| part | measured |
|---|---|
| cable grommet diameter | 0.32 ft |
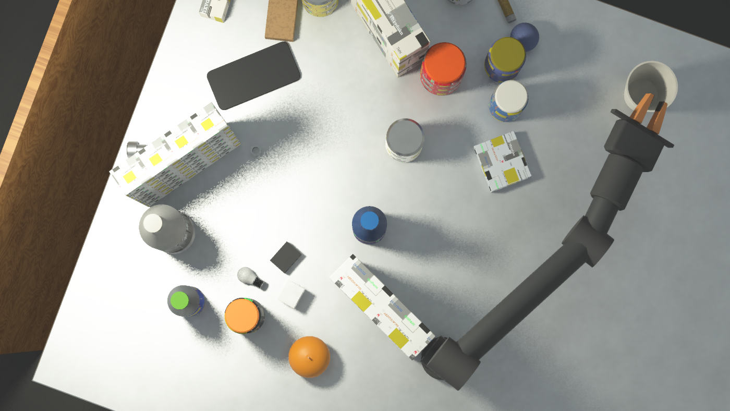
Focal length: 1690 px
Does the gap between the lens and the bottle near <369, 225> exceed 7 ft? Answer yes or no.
yes
